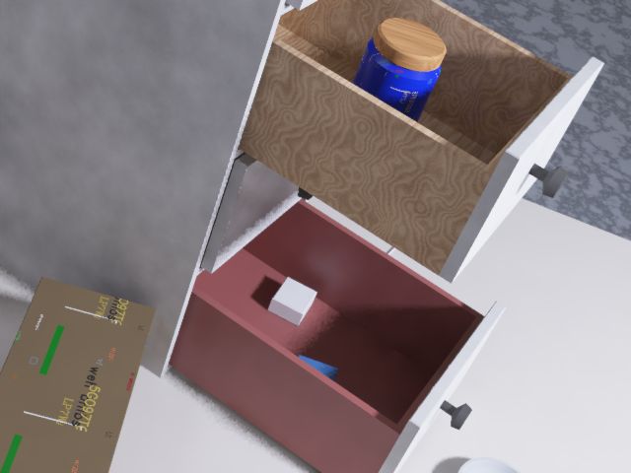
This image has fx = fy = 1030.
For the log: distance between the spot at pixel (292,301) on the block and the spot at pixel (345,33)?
0.301 m

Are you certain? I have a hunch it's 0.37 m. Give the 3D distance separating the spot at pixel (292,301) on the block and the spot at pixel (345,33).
0.301 m

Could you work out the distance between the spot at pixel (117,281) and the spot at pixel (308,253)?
0.238 m

